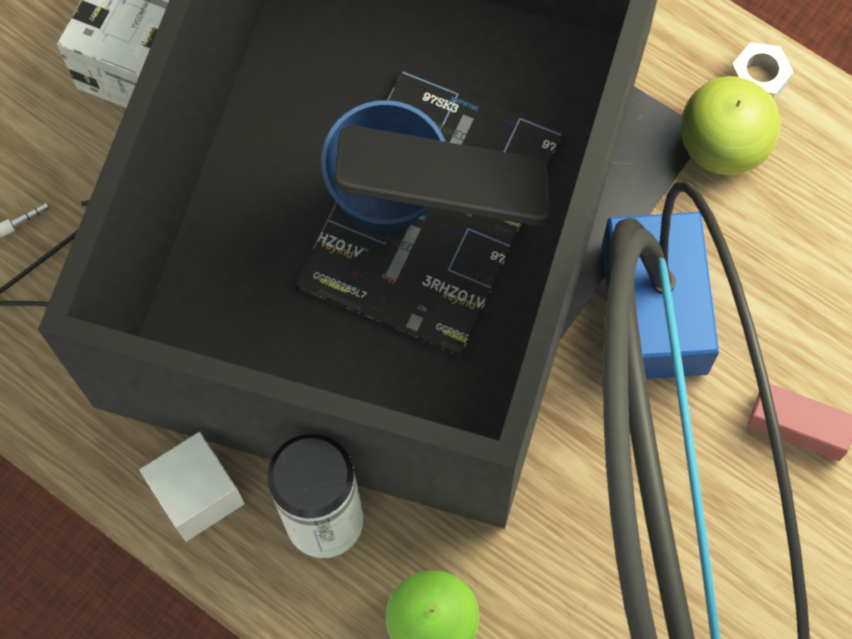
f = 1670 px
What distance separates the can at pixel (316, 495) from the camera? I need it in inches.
39.8
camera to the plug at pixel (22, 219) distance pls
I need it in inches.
47.6
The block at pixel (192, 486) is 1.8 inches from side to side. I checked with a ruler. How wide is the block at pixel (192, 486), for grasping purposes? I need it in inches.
1.8
